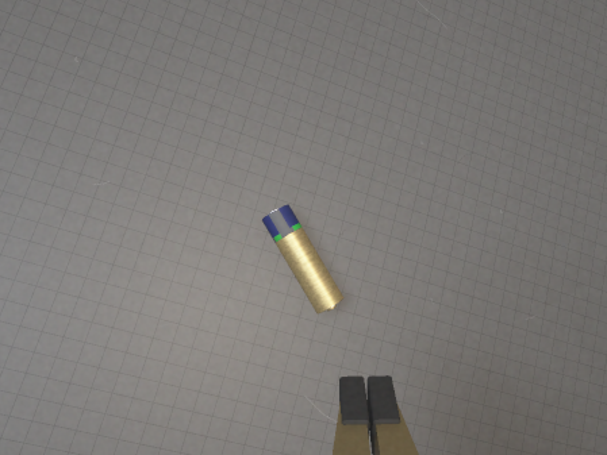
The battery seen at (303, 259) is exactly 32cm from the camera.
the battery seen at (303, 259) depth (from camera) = 32cm.
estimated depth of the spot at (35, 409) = 29.4cm.
